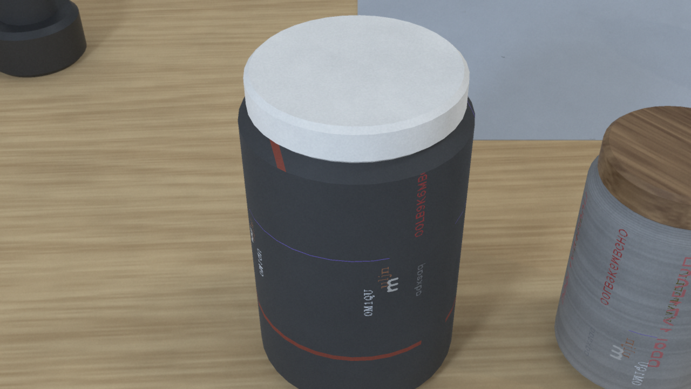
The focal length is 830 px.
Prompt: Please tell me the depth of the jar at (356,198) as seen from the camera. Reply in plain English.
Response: Looks like 11.2 inches.

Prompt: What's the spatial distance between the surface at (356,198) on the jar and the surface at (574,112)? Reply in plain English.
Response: My estimate is 11.7 inches.

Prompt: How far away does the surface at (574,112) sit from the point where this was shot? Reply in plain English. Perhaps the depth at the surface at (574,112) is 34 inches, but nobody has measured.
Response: 21.2 inches from the camera.

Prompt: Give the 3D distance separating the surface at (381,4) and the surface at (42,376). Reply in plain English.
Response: Approximately 15.9 inches.

